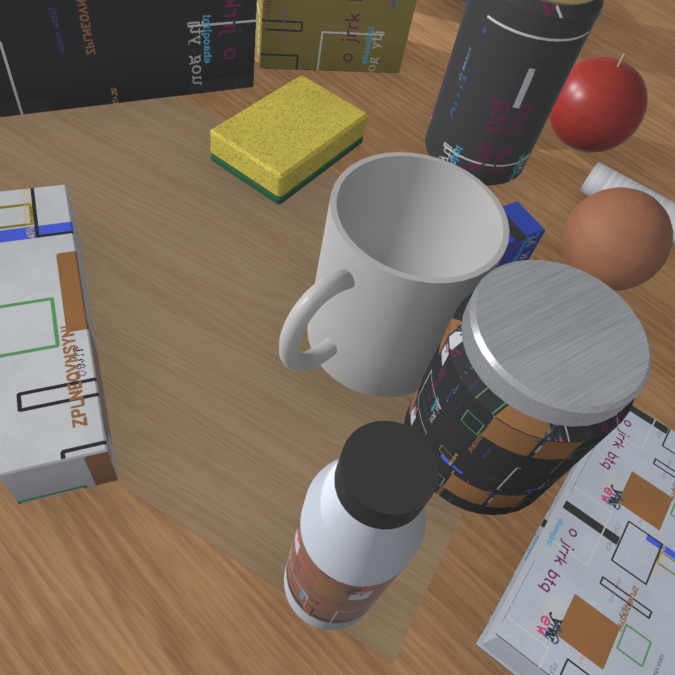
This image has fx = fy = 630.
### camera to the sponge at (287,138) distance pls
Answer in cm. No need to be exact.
43 cm

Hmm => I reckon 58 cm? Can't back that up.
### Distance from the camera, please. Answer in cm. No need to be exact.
43 cm

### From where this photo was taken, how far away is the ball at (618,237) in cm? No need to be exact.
38 cm

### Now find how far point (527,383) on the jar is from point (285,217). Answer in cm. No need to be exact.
24 cm

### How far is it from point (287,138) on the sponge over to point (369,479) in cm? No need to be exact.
31 cm

